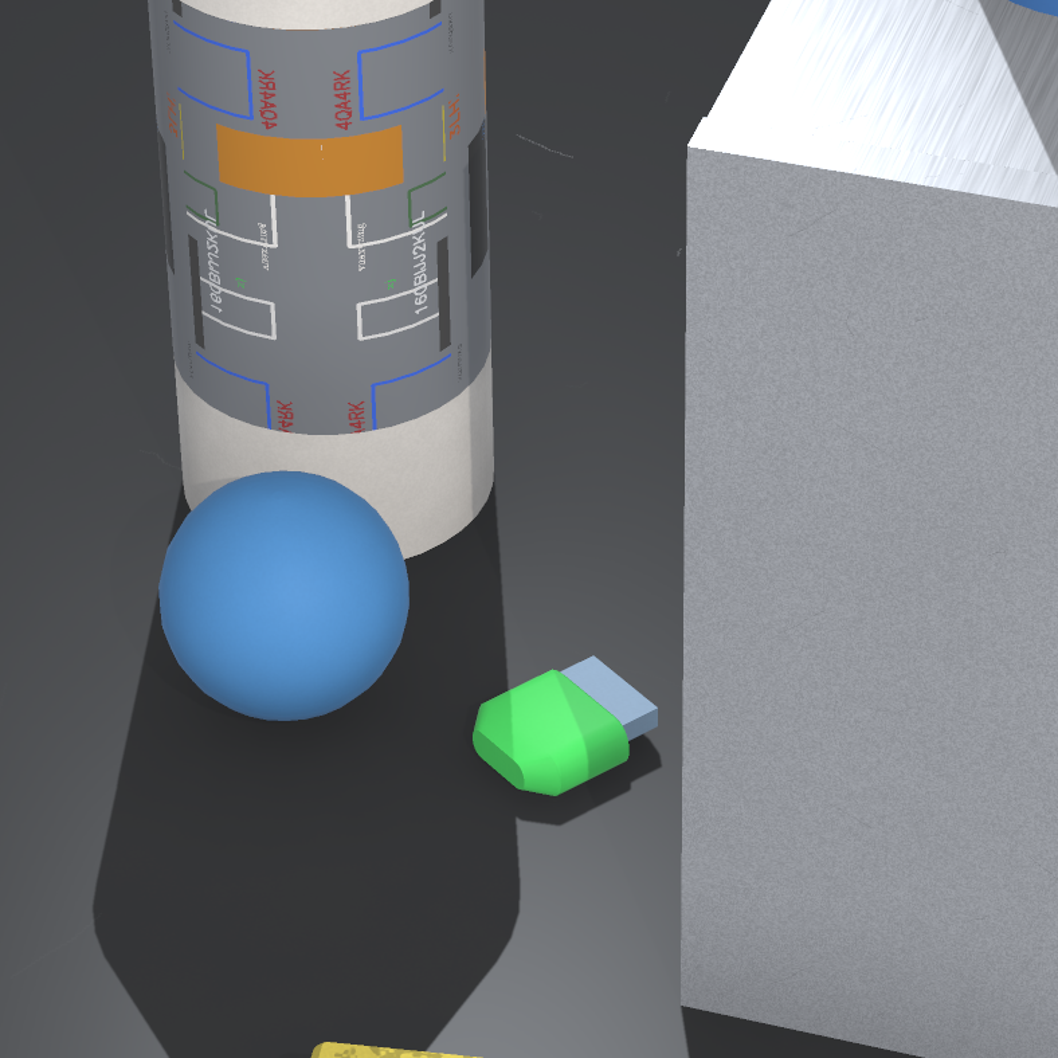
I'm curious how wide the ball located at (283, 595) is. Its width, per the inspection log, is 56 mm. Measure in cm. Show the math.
True size = 5.6 cm (your figure)
So the width is 5.6 cm.
